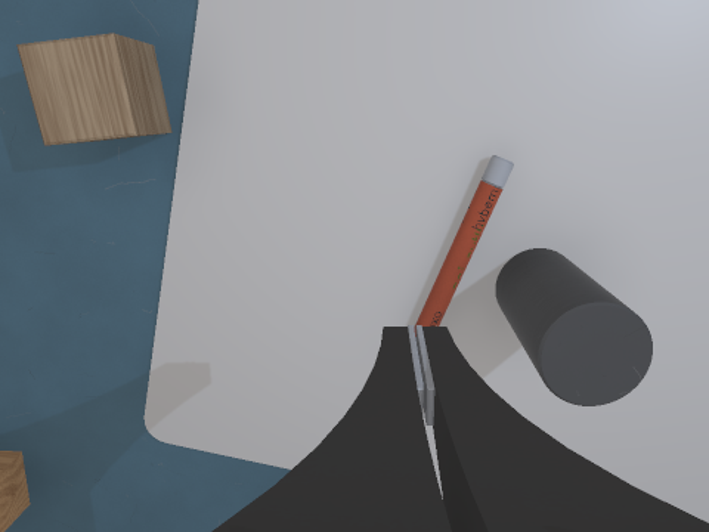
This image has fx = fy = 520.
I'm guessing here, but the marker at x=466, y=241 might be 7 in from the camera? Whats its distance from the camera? 9.7 in
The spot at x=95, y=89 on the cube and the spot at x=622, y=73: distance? 8.9 in
